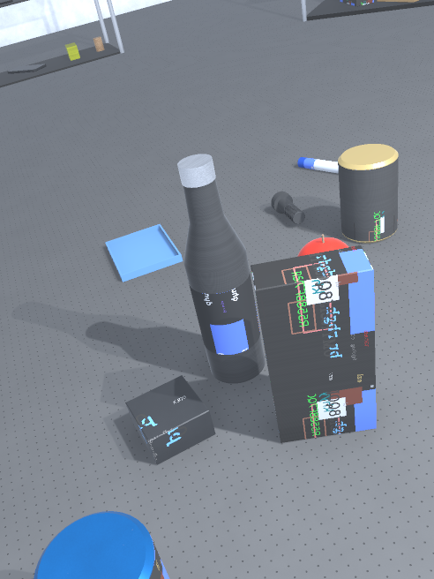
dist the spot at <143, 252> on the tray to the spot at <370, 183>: 34 centimeters.
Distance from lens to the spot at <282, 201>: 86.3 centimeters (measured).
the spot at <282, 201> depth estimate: 86.3 centimeters.
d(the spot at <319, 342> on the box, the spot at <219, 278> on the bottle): 11.7 centimeters.
